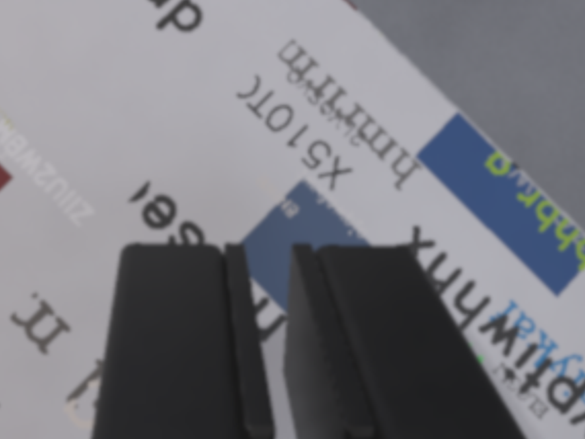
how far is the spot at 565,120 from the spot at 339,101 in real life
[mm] 53 mm.
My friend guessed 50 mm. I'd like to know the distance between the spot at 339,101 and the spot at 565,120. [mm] 53 mm.
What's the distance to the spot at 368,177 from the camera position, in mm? 115 mm.
